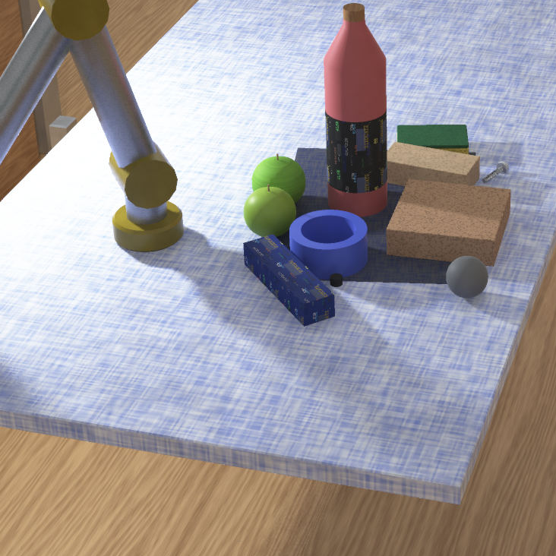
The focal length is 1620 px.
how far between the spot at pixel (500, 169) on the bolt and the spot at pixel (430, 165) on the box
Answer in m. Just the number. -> 0.12
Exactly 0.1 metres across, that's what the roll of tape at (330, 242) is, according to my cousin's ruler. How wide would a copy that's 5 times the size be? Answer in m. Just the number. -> 0.5
